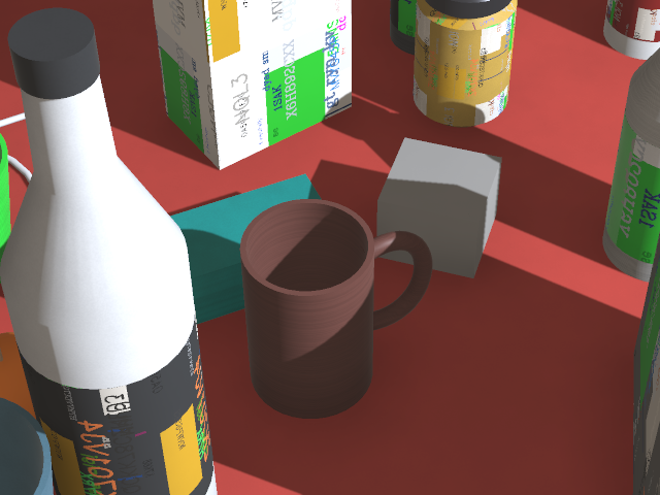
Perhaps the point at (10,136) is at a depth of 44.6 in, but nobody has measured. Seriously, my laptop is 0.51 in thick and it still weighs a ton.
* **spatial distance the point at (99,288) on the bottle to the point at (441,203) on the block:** 11.7 in.
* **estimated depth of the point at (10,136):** 36.3 in.
